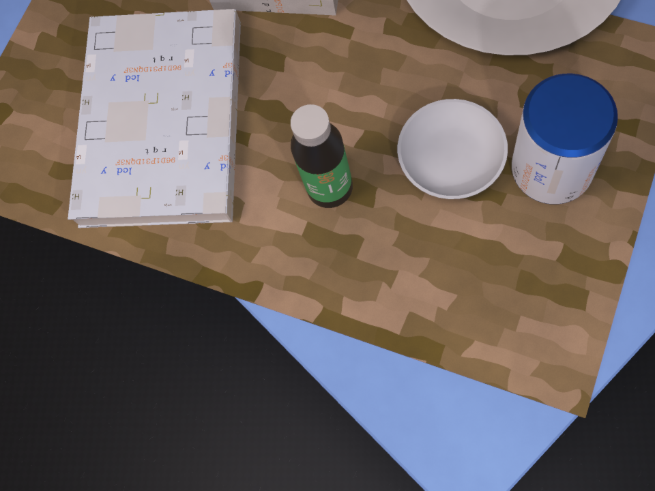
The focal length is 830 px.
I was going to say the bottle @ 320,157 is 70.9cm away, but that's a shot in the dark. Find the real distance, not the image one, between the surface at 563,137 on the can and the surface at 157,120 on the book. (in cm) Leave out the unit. 37.4
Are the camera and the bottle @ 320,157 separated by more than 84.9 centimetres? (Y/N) N
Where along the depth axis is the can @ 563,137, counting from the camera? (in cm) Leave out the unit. 63.7
